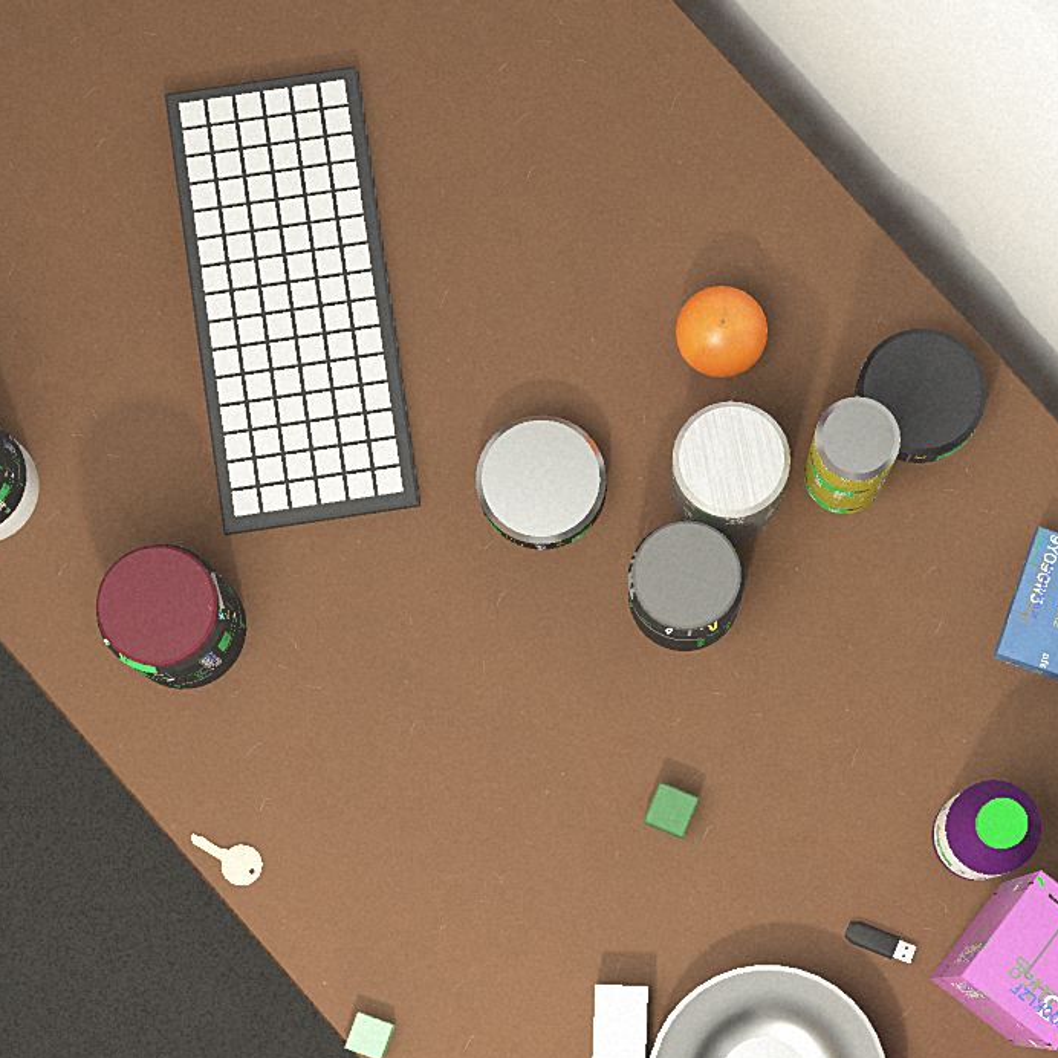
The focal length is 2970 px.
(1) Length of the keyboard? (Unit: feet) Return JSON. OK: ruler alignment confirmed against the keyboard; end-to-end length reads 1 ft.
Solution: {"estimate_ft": 1}
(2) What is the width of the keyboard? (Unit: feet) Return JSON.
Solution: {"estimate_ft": 0.4}
